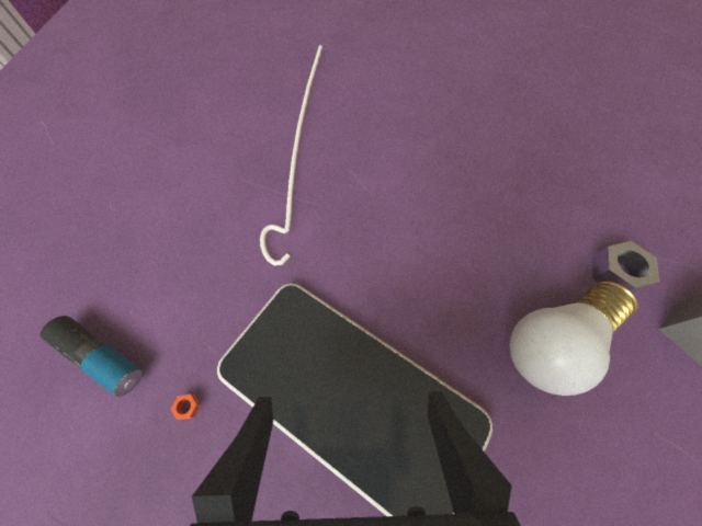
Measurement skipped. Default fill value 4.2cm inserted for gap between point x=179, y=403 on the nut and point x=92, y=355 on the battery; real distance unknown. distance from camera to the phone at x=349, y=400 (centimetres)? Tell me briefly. 19.6cm or so.
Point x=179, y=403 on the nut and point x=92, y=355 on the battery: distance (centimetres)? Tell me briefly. It's about 5.8cm.
